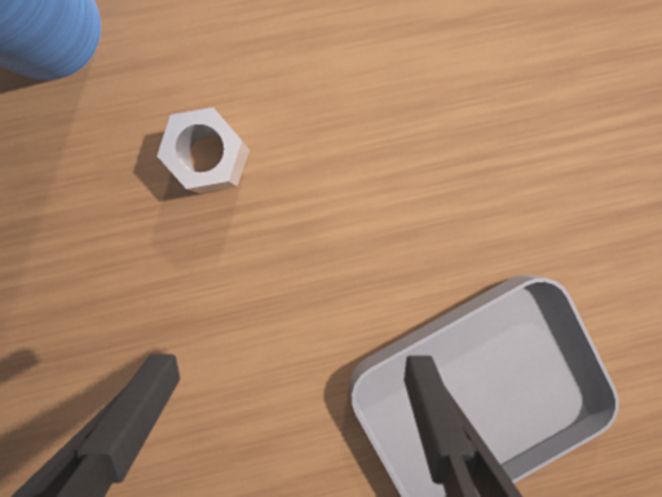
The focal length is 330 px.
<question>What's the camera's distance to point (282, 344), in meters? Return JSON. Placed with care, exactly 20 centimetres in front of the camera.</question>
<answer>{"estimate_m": 0.2}</answer>
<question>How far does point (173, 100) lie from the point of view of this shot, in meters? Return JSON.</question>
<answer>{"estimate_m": 0.189}</answer>
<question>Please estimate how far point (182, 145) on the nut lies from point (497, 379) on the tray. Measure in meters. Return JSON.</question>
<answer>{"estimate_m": 0.231}</answer>
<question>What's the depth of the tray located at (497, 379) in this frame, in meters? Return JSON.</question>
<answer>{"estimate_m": 0.205}</answer>
